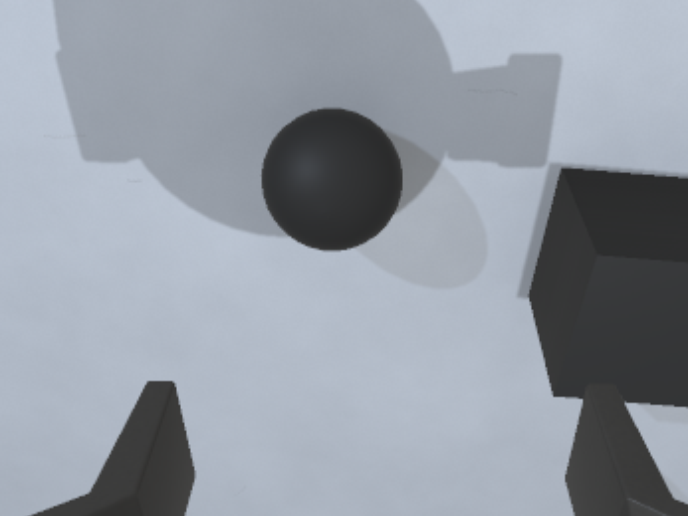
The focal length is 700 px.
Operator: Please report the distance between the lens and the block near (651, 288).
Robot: It's about 178 millimeters away.
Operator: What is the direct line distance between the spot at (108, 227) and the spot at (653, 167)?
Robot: About 176 millimeters.
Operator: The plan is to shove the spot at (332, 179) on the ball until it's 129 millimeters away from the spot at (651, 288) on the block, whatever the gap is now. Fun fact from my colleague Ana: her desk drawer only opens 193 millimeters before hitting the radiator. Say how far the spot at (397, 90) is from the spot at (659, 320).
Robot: approx 97 millimeters
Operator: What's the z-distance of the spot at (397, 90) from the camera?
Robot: Roughly 205 millimeters from the viewpoint.
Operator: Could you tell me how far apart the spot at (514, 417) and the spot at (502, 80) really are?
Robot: Looks like 137 millimeters.
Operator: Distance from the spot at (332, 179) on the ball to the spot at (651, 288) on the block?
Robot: Somewhere around 87 millimeters.
